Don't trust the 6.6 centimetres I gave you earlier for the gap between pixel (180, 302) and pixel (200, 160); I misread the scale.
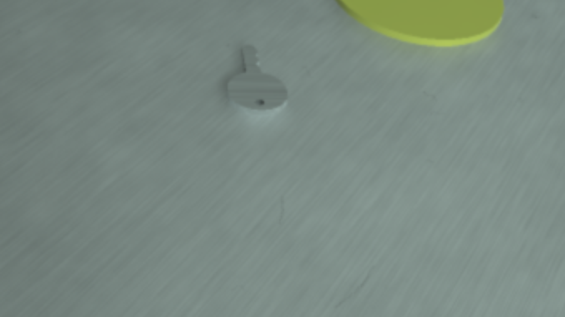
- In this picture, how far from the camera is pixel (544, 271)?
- 34.5 centimetres
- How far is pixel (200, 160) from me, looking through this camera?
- 36.6 centimetres
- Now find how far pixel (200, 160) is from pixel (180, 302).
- 7.2 centimetres
